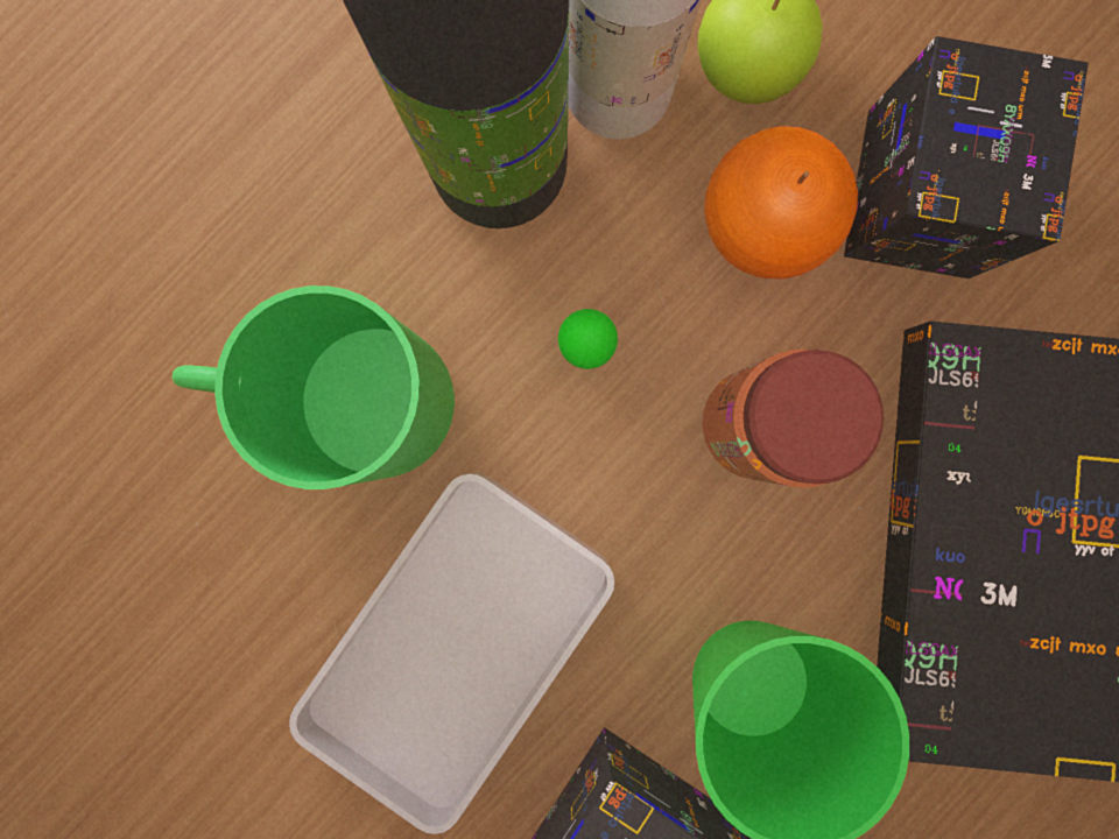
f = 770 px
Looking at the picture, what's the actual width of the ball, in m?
0.03 metres.

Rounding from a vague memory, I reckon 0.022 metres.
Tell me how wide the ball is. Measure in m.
0.03 metres.

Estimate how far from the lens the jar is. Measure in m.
0.319 metres.

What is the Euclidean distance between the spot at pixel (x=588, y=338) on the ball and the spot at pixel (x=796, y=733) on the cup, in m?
0.231 metres.

